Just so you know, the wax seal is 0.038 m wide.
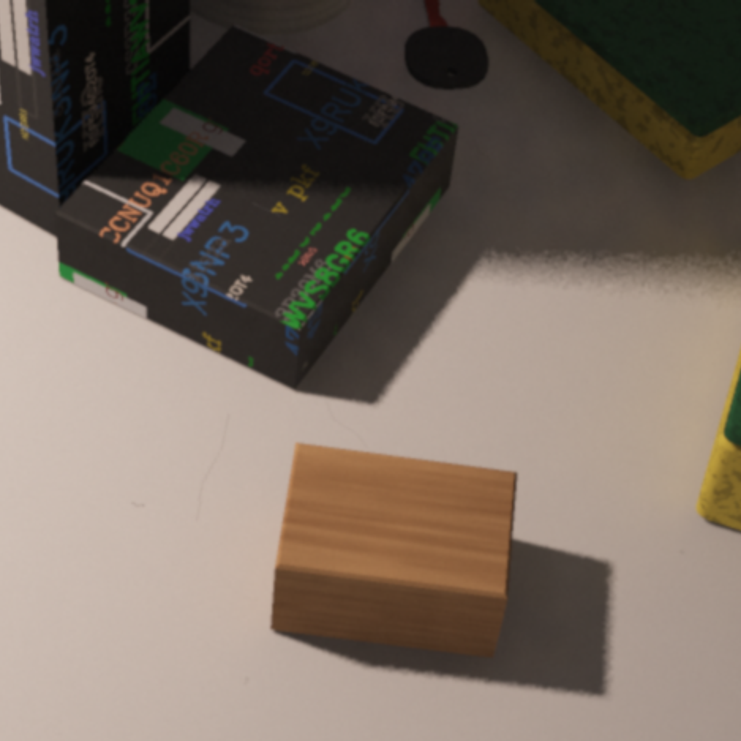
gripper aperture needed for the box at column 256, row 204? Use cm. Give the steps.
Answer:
Depth ≈ 55.5 cm
Opposite edges: (127, 137), (389, 263)
Size in pixels = √((389 - 127)² + (263 - 137)²) = 291 px
Focal length ≈ 1970 px
Real size = depth × size in pixels / focal length = 55.5 × 291 / 1970 = 8.2 cm
